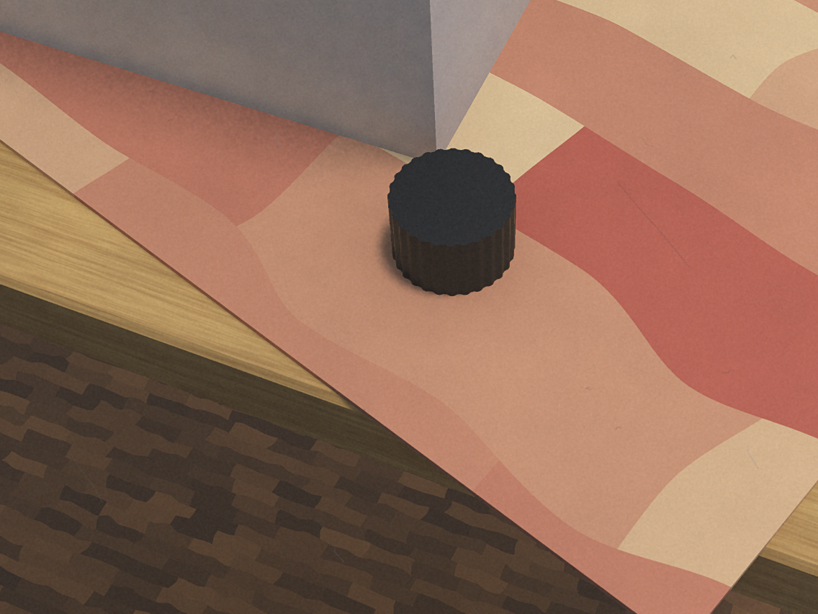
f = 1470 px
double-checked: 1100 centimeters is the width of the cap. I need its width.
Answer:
It looks closer to 3.5 centimeters, so I'd double-check that 1100 centimeters.
